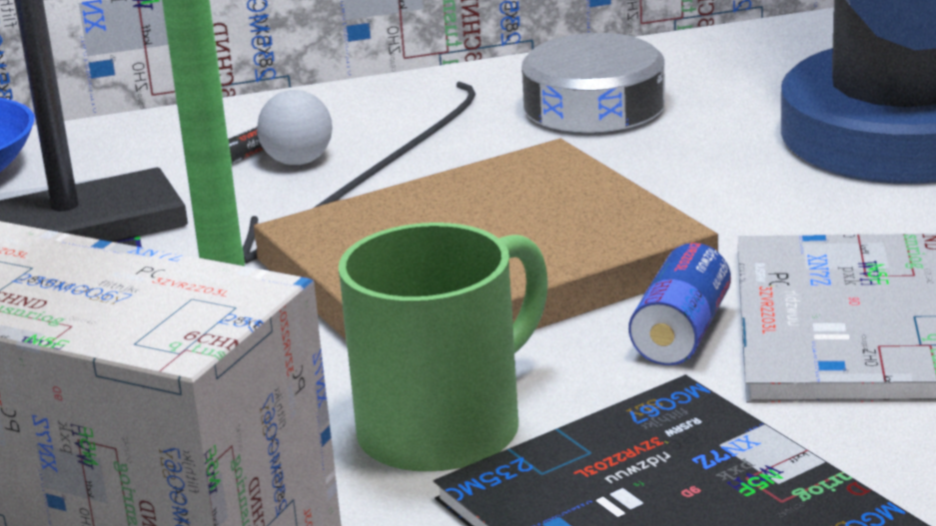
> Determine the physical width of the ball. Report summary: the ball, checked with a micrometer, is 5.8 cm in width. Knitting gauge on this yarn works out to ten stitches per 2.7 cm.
5.8 cm.
